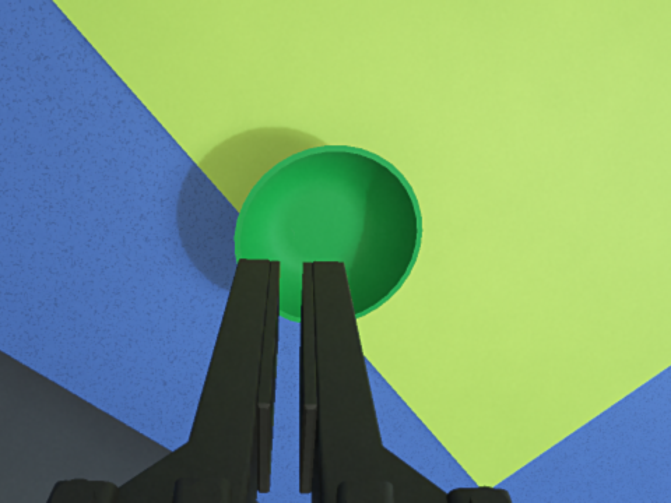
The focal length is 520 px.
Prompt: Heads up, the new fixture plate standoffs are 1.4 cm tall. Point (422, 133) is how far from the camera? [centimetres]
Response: Around 28.1 cm.

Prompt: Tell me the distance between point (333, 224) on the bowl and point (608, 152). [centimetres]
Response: Around 16.8 cm.

